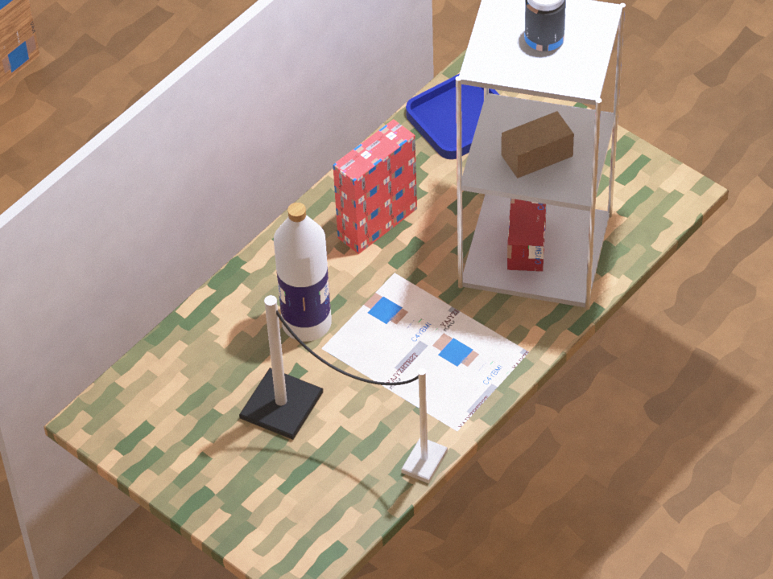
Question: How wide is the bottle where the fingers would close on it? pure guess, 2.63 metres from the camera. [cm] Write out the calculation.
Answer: Depth ≈ 439.0 cm
Opposite edges: (277, 274), (327, 269)
Span in the image = sqrt((327 - 277)^2 + (274 - 269)^2) = 50 px
Focal length ≈ 2570 px
Actual span = depth * span in the image / focal length = 439.0 * 50 / 2570 = 8.5 cm
